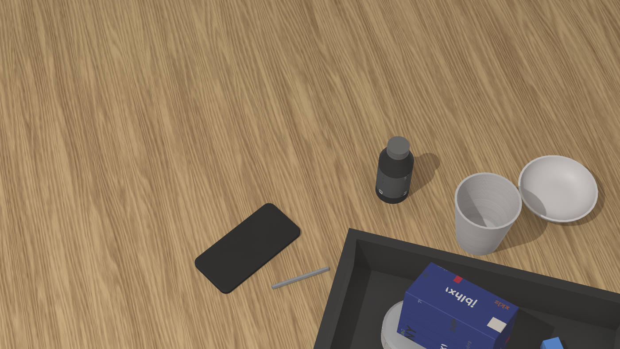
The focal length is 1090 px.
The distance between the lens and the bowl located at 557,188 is 154 cm.
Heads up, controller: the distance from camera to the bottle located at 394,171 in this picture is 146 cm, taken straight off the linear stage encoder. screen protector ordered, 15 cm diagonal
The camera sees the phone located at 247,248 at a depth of 147 cm.
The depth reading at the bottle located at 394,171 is 146 cm.
